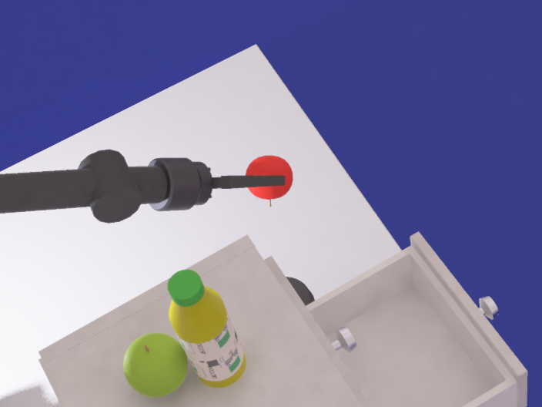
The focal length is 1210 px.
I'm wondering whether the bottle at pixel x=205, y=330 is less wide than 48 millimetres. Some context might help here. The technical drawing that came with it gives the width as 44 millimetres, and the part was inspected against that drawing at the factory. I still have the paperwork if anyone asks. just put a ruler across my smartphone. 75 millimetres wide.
yes

